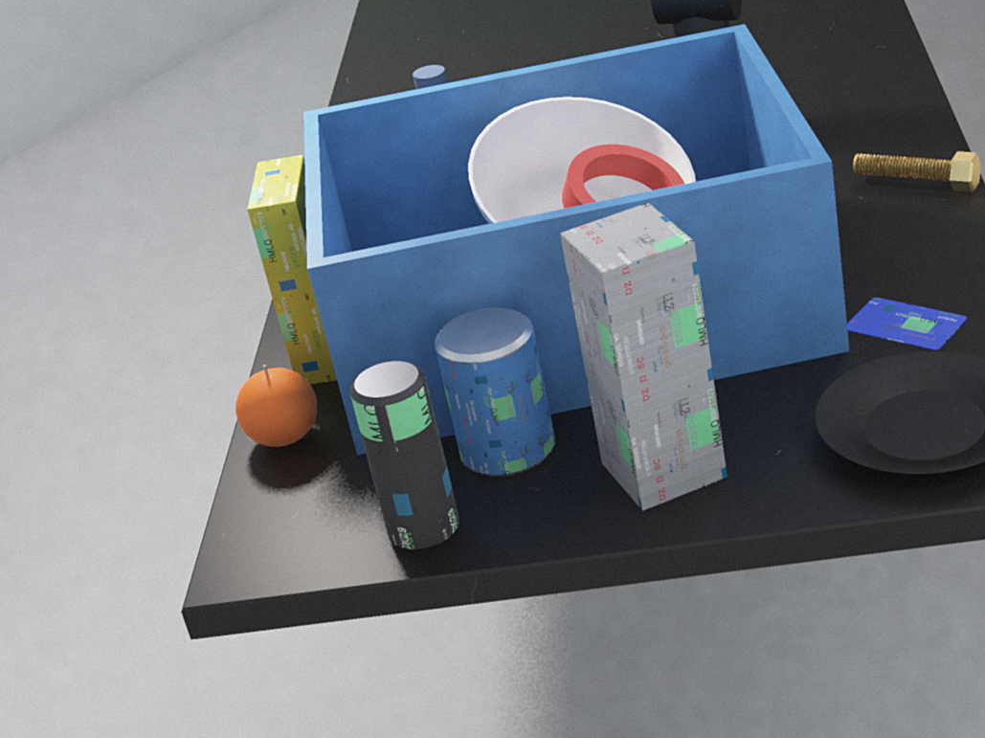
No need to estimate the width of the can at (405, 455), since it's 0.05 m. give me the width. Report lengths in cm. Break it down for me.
True size = 5.0 cm (as stated)
No estimate is needed, so the answer is 5.0 cm.
